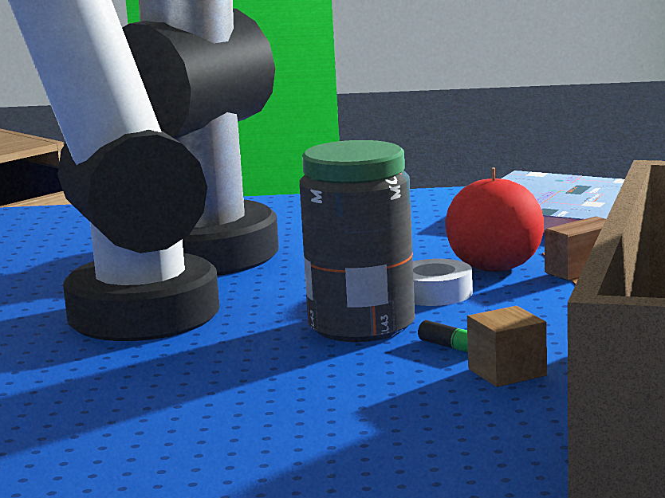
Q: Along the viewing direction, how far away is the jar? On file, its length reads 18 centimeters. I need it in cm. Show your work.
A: Physical span ≈ 18.0 cm (from the question)
Edge pixels: (352, 140), (362, 341)
Apparent span = √((362 − 352)² + (341 − 140)²) = 201 px
Focal length ≈ 1480 px
Distance from the camera = focal length × physical span ÷ apparent span = 1480 × 18.0 ÷ 201 = 132.5 cm
